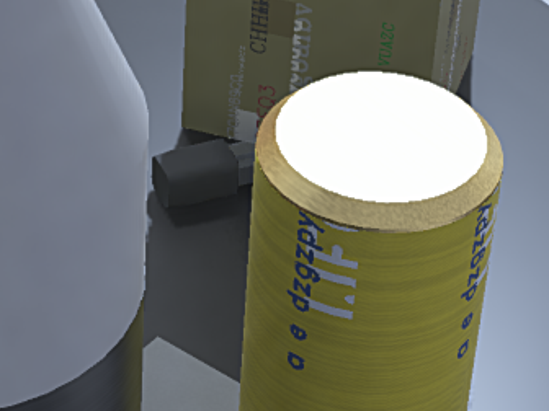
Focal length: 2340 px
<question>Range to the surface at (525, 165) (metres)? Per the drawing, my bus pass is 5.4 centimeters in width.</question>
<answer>Around 0.711 m.</answer>
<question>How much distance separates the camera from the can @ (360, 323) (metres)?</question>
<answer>Around 0.498 m.</answer>
